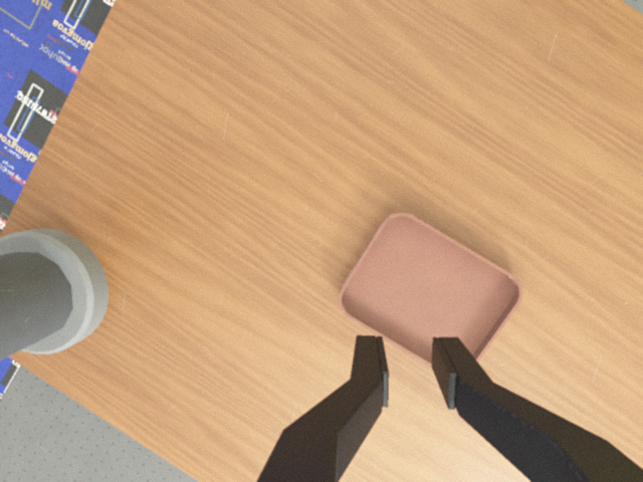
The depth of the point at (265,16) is 11 in.
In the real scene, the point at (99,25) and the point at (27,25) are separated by 7 in, point to point.
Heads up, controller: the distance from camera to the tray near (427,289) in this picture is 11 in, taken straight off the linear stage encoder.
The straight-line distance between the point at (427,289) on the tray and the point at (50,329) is 10 in.
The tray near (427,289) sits 11 in from the camera.
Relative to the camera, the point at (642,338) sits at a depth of 11 in.
